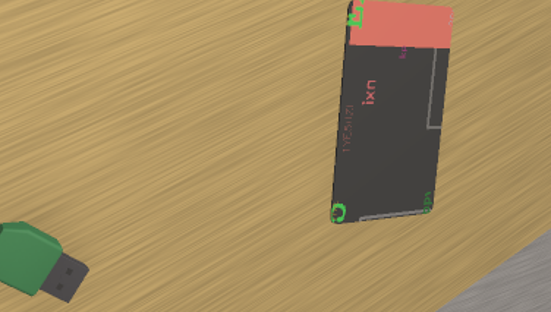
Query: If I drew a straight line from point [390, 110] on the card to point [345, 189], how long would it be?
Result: 3.6 centimetres
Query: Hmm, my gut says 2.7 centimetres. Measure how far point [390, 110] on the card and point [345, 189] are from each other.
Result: 3.6 centimetres
